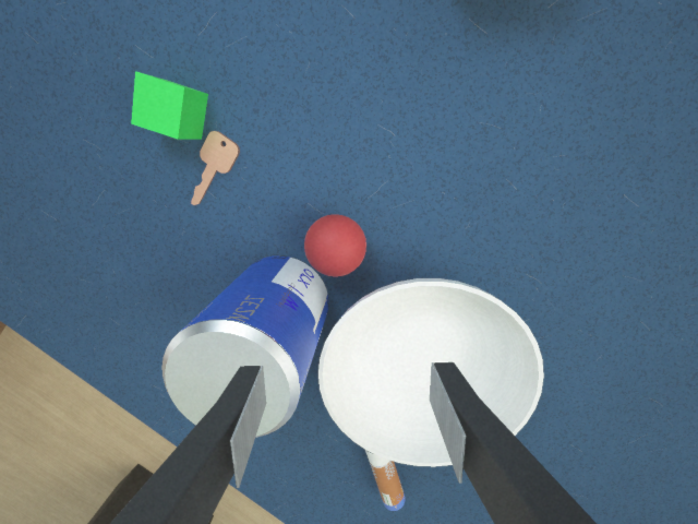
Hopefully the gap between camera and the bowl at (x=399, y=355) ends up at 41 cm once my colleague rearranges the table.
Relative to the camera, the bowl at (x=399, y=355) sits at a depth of 28.5 cm.
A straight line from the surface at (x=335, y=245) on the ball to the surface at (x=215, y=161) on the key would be 11 cm long.
